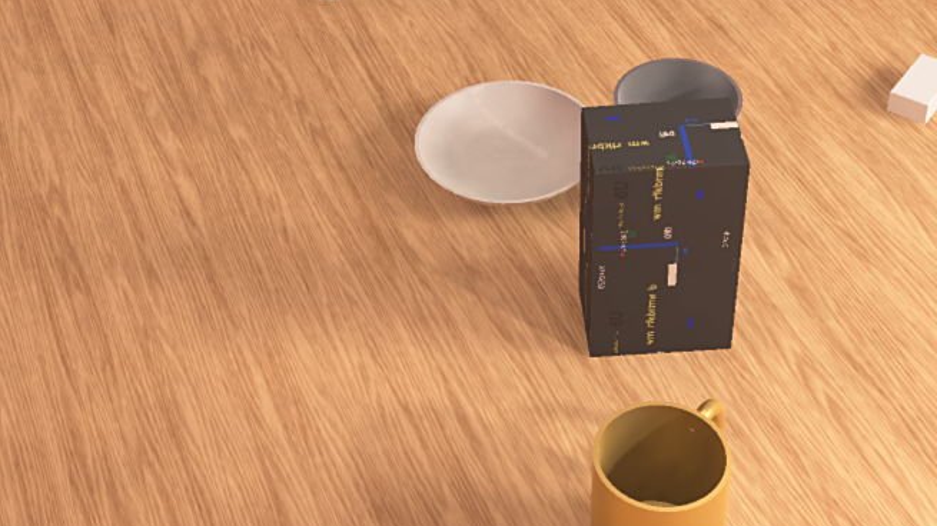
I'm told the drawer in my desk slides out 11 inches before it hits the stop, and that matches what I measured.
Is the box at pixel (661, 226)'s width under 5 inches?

Yes.

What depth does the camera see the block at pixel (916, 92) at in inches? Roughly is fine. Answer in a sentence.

The scene depth at the block at pixel (916, 92) is 49 inches.

